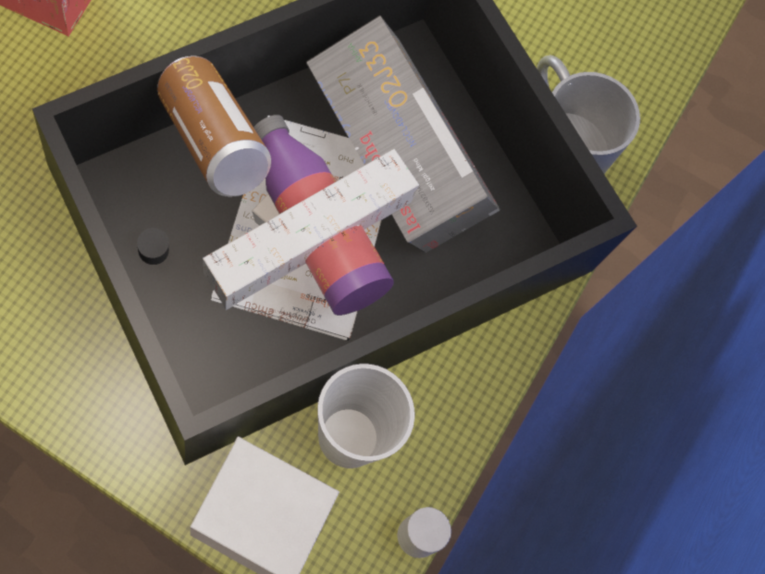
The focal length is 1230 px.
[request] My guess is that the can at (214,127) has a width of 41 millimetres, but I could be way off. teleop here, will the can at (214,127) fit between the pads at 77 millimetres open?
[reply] Yes.
